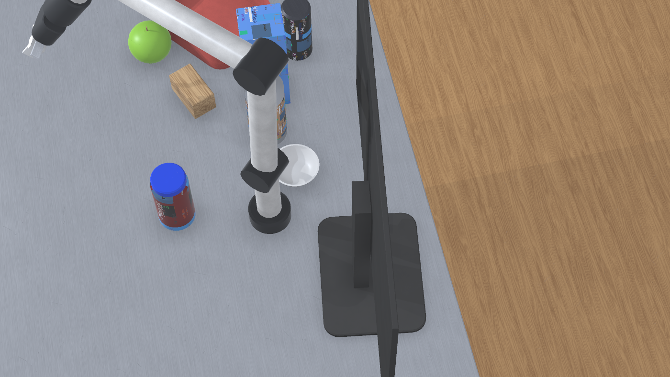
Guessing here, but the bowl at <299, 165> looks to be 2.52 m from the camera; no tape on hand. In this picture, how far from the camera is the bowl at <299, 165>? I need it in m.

approximately 2.29 m

